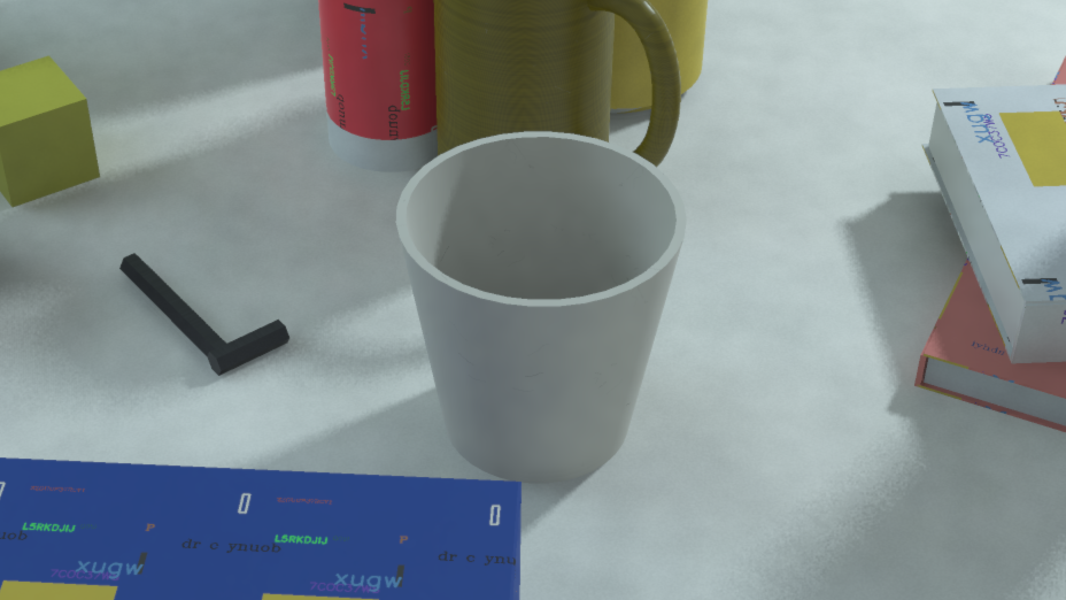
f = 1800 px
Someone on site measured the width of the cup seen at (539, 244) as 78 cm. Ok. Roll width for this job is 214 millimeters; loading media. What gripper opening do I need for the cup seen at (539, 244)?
Roughly 78 millimeters. The 78 cm figure must have the wrong number or unit.
